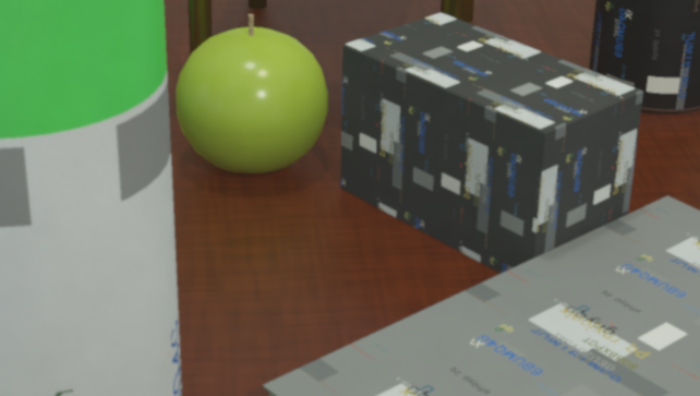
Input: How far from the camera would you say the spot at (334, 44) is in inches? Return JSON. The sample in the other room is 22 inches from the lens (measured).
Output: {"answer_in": 33}
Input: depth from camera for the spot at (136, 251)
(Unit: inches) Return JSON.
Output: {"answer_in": 16}
